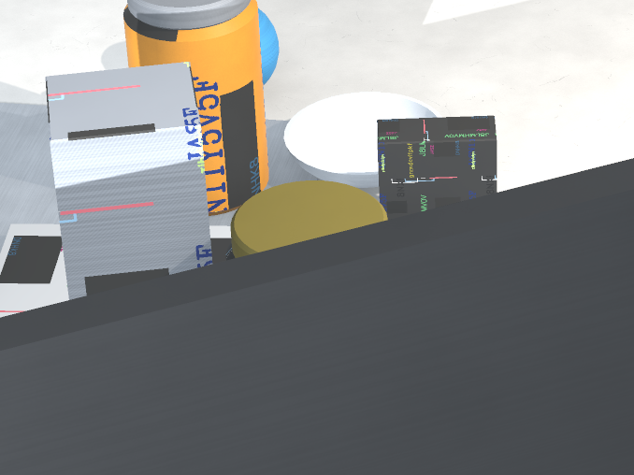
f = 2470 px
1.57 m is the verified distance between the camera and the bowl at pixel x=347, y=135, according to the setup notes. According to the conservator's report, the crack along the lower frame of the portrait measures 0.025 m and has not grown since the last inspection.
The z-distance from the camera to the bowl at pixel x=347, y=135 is 1.57 m.
